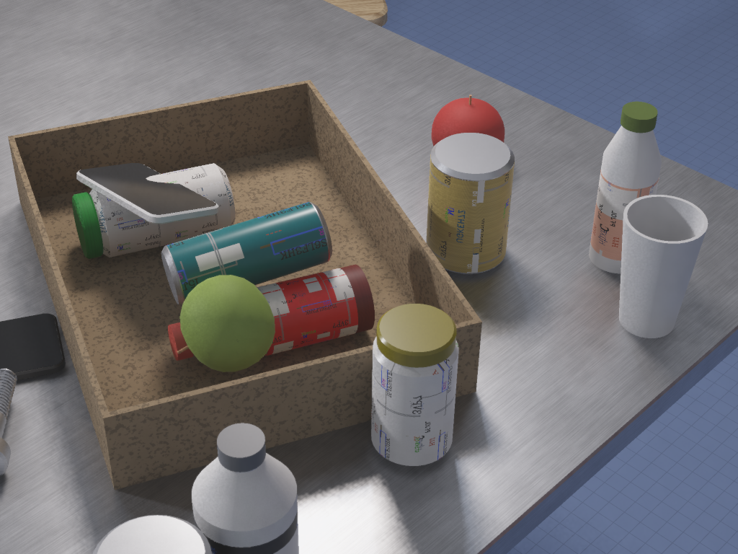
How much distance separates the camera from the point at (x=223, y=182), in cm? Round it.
120
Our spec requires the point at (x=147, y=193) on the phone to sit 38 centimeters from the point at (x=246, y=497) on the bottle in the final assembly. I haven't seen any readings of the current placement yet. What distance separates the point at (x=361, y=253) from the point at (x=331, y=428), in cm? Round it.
23
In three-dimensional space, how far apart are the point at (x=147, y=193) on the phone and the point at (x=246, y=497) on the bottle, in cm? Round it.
41
